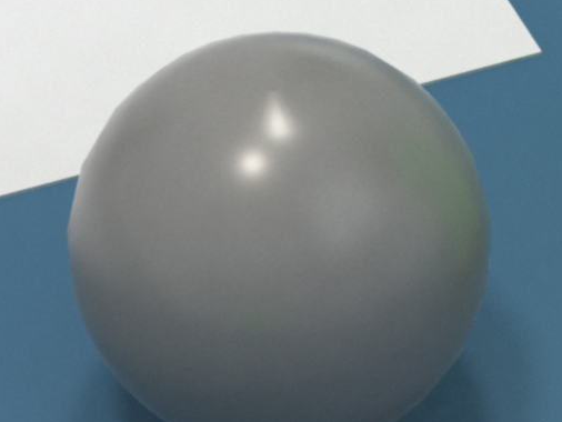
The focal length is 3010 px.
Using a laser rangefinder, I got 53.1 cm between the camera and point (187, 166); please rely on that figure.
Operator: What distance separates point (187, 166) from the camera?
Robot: 53.1 cm.
